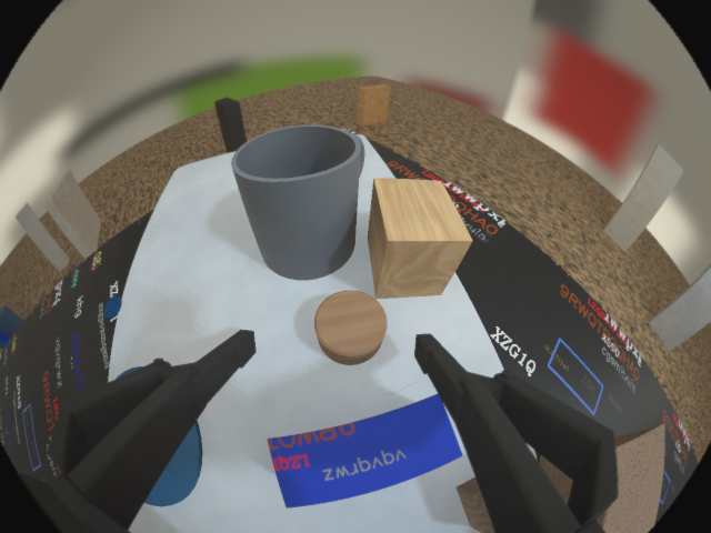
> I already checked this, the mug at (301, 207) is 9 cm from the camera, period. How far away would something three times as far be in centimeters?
27
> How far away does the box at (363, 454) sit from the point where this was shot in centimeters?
5.8
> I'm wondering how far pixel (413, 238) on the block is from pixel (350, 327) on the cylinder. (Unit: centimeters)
4.3
